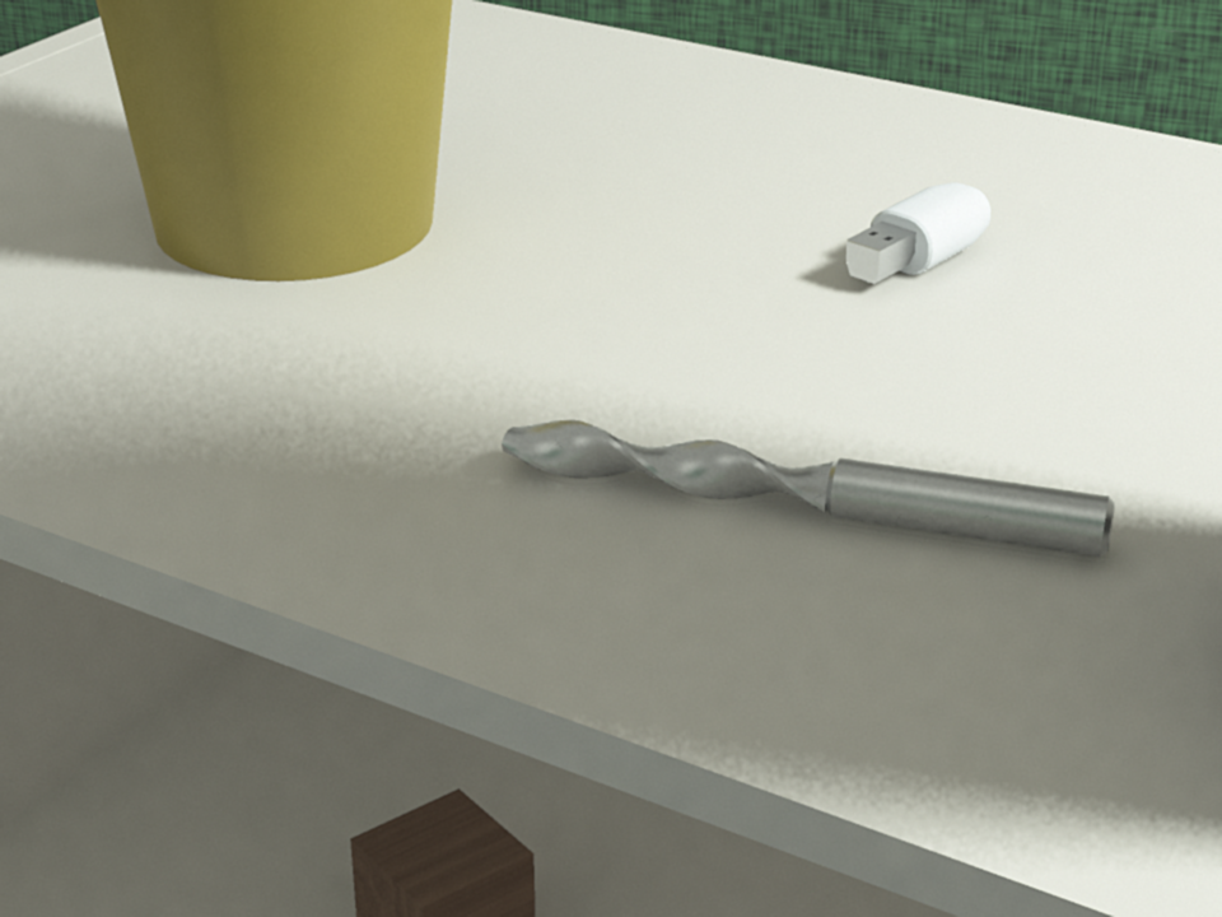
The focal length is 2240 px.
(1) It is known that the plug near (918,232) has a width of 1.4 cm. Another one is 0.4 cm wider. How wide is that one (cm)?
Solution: 1.8
